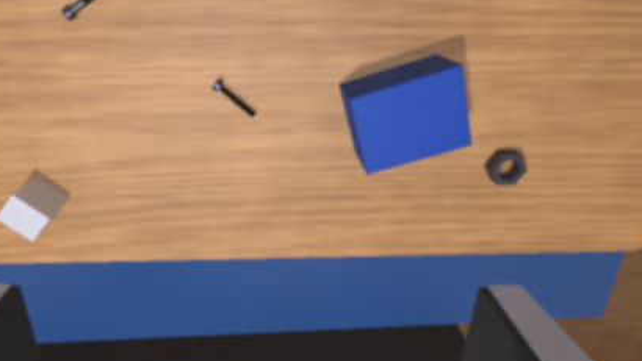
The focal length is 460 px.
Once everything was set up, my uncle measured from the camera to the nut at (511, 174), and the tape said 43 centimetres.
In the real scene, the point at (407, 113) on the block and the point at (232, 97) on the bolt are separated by 14 centimetres, point to point.
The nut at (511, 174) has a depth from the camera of 43 centimetres.
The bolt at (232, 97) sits 38 centimetres from the camera.
